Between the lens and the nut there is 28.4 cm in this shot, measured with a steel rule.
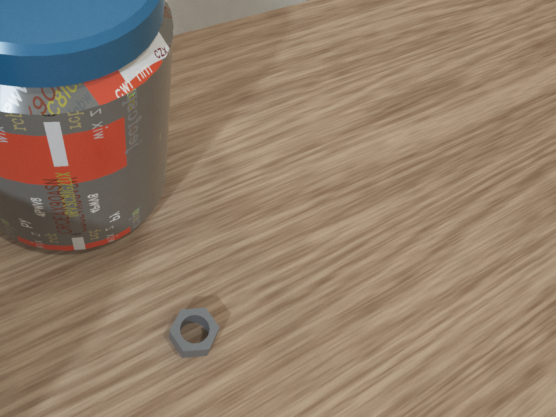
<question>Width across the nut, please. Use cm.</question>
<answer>2.2</answer>
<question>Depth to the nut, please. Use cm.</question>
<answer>28.4</answer>
